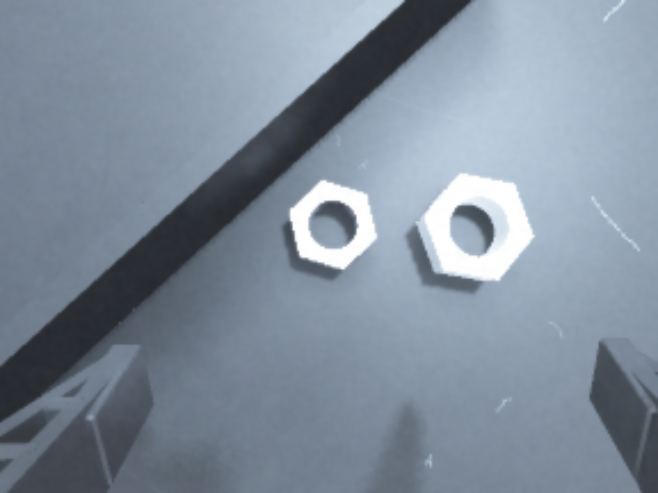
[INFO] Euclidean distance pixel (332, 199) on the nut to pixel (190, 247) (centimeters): 4.8
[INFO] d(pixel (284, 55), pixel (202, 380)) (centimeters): 11.5
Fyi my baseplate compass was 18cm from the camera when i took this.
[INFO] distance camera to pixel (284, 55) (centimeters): 21.3
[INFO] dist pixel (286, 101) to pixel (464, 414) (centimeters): 12.4
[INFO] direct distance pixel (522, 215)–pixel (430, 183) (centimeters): 3.5
